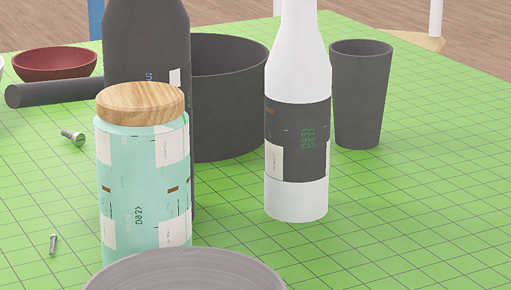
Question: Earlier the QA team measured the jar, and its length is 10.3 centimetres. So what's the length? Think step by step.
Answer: True span ≈ 10.3 cm (from the question)
No estimate is needed, so the answer is 10.3 cm.
